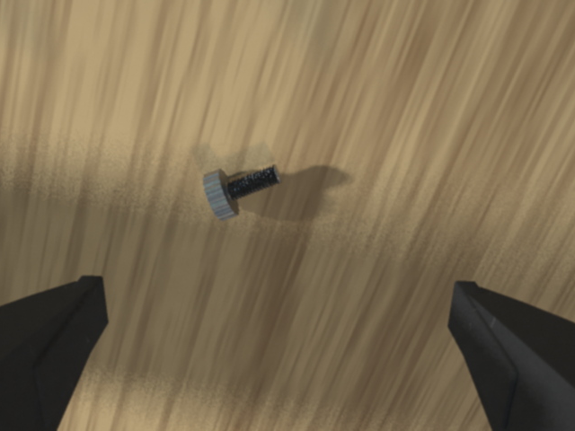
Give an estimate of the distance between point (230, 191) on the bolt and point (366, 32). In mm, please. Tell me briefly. Around 76 mm.
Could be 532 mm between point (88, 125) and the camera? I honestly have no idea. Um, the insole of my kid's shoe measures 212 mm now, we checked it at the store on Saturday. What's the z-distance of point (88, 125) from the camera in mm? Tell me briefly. I'd say 191 mm.
